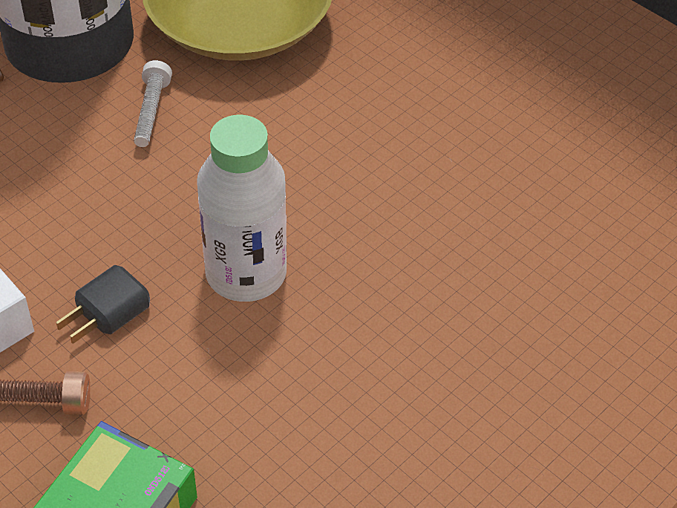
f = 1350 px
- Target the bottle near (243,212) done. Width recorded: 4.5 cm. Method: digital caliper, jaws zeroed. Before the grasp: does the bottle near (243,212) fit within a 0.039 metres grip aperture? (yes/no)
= no
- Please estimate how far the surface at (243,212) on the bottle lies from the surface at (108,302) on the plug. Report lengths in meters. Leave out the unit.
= 0.097
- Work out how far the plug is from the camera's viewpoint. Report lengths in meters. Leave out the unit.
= 0.736
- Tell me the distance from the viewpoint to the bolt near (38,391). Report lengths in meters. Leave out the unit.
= 0.701
